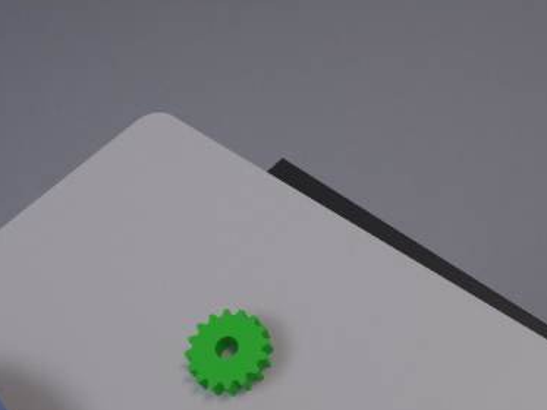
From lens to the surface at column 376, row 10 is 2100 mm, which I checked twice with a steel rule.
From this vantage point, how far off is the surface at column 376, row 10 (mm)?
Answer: 2100
